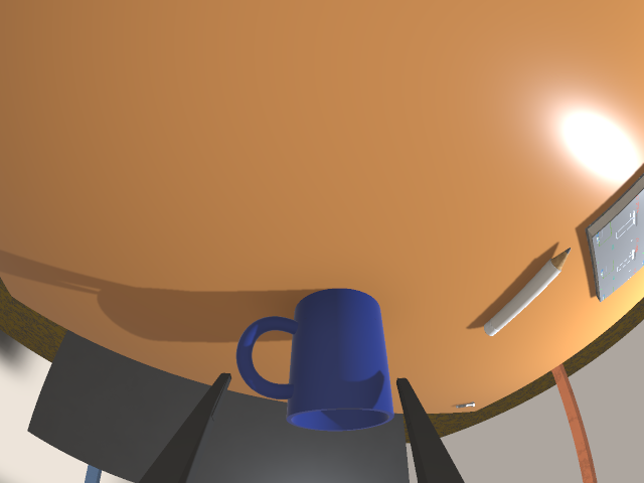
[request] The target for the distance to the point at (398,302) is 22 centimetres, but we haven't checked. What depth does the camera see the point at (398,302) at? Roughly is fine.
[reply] Roughly 20 centimetres.
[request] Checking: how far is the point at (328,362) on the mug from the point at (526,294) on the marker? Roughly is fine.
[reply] Roughly 17 centimetres.
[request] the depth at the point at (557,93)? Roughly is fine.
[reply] Roughly 10 centimetres.
